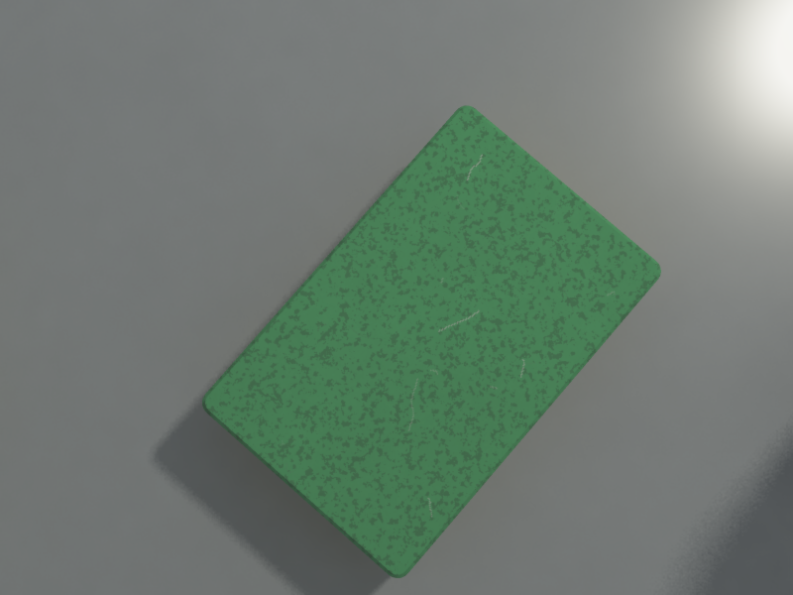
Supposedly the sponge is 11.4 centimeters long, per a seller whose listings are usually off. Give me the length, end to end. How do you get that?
Depth ≈ 30.0 cm
Endpoints: (298, 493), (566, 186)
Apparent size = √((566 − 298)² + (493 − 186)²) = 408 px
Focal length ≈ 1120 px
Real size = depth × apparent size / focal length = 30.0 × 408 / 1120 = 10.9 cm
